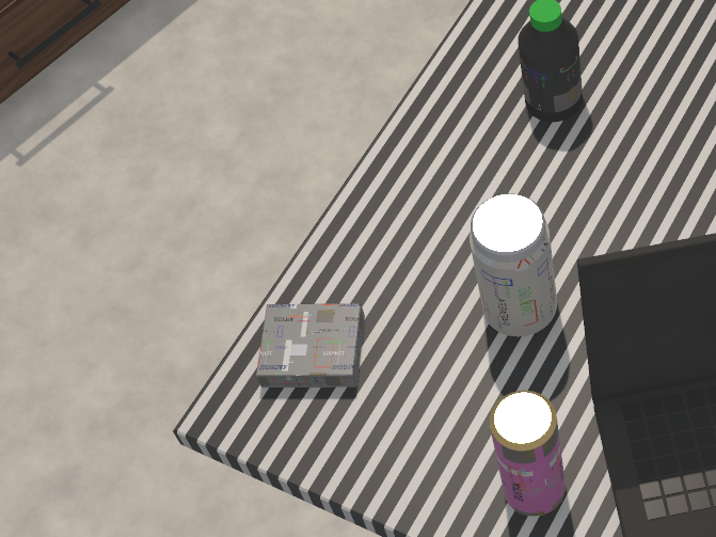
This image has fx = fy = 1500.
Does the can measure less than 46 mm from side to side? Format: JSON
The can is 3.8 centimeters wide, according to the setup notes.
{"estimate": true}
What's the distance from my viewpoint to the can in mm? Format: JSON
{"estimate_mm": 859}
